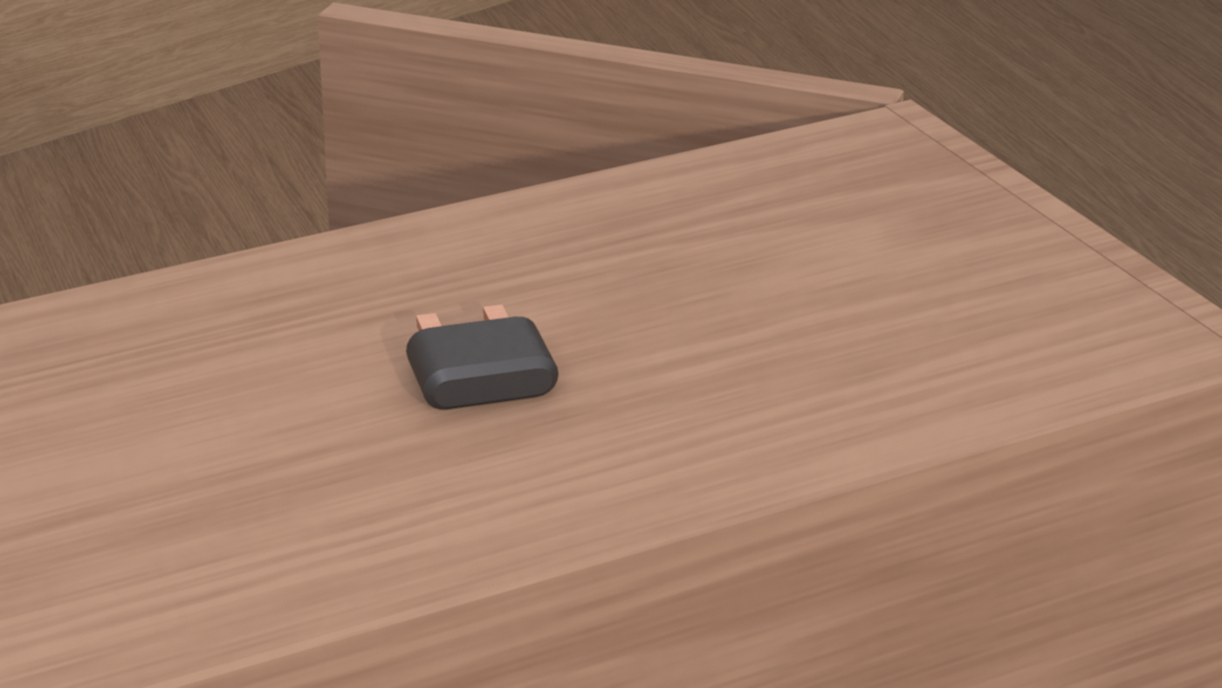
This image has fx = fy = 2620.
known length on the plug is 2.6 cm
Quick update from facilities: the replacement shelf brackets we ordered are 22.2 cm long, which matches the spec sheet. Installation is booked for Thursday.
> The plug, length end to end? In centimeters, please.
2.6 centimetres
